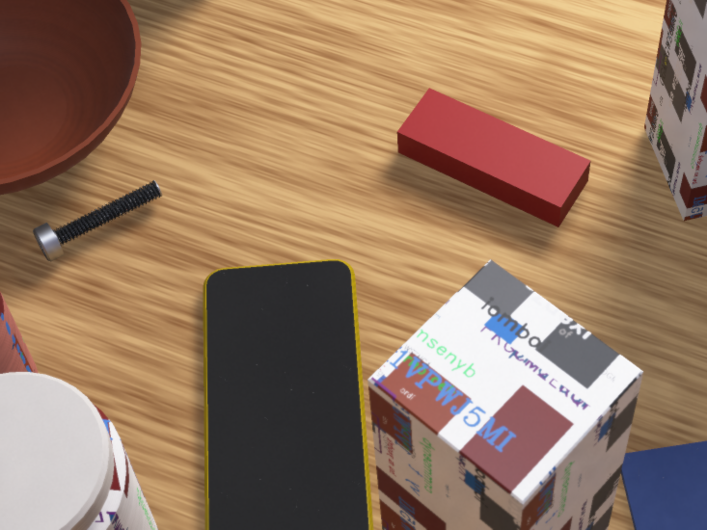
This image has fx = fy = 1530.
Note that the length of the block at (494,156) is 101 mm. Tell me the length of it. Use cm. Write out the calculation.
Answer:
Physical span = 10.1 cm (your figure)
No estimate is needed, so the answer is 10.1 cm.
